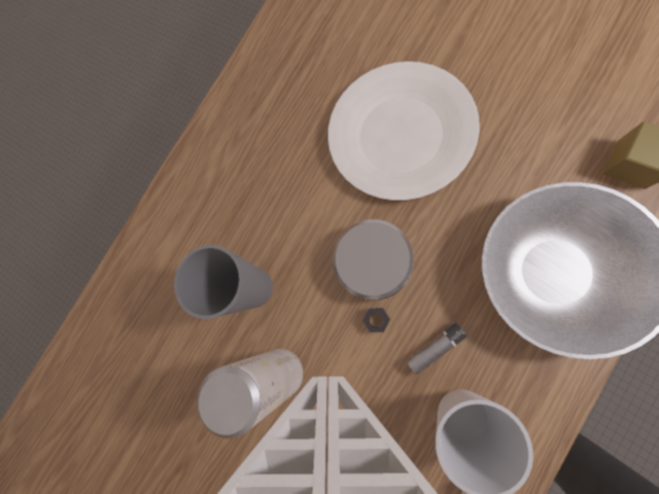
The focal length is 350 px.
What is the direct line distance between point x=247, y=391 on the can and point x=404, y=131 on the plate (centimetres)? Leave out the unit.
32.5
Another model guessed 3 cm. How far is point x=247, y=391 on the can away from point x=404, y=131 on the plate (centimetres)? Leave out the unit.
32.5
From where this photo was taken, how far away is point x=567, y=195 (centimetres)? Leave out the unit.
34.3
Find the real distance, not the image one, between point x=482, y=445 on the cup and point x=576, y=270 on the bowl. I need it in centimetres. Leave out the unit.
19.6
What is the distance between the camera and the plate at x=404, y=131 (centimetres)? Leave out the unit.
41.7
